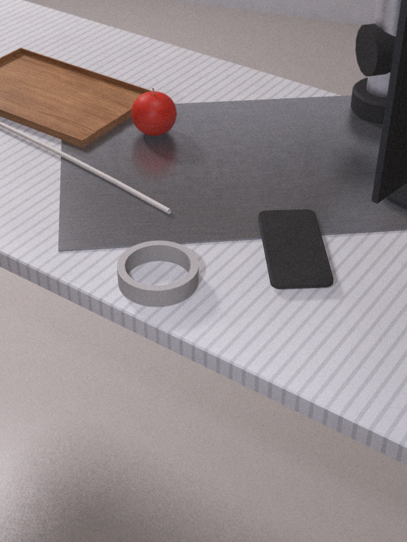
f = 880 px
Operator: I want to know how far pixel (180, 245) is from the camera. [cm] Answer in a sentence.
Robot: Seen from the camera, pixel (180, 245) lies at a depth of 103.9 centimetres.
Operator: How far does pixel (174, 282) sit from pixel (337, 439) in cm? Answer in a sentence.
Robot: The direct distance between pixel (337, 439) and pixel (174, 282) works out to 118.2 centimetres.
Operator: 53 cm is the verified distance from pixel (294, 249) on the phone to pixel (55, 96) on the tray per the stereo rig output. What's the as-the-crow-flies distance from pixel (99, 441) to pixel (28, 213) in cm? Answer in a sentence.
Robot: The vector from pixel (99, 441) to pixel (28, 213) has a length of 103 centimetres.
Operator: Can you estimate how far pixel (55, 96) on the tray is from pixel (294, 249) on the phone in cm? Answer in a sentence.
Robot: Measured in 3D, the distance from pixel (294, 249) on the phone to pixel (55, 96) on the tray is 53 centimetres.
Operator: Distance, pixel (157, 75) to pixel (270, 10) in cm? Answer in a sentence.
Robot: Taking depth into account, pixel (157, 75) and pixel (270, 10) are 278.5 centimetres apart.
